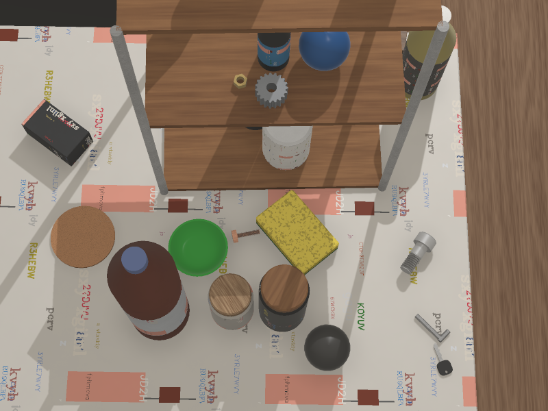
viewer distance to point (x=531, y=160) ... 2.34 meters.
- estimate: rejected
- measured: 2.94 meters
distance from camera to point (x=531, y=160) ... 2.94 meters.
